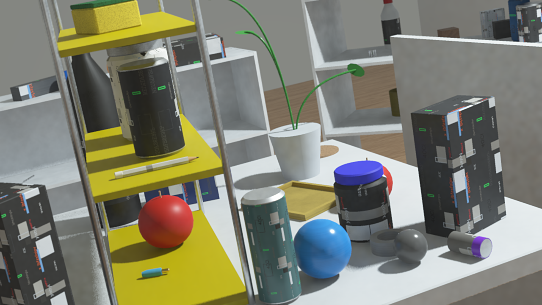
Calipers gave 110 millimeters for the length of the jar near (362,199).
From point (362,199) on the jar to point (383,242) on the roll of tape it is 68 millimeters.
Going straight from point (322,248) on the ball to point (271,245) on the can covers 70 millimeters.
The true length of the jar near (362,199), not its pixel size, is 110 millimeters.
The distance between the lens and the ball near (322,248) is 946 millimeters.
